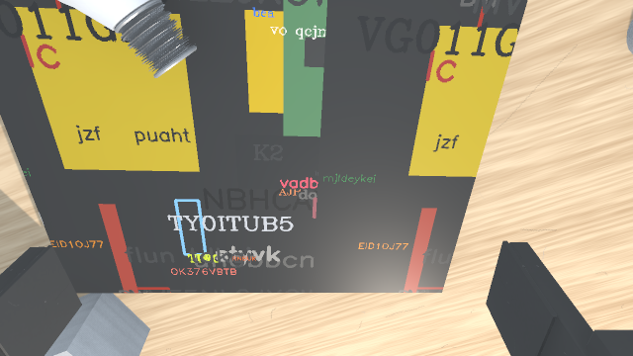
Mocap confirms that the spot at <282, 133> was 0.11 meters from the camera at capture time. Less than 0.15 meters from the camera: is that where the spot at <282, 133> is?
yes
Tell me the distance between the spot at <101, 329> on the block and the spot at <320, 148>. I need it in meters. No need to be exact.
0.11
